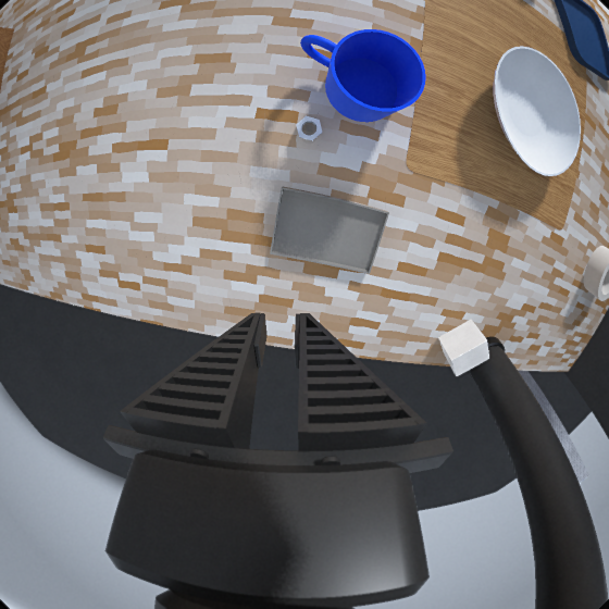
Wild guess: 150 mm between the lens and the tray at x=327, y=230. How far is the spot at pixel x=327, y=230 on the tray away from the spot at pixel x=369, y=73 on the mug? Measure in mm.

201 mm

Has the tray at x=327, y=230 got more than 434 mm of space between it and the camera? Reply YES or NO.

NO

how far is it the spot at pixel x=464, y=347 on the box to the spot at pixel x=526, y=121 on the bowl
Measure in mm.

356 mm

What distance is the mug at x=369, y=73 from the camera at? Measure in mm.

208 mm

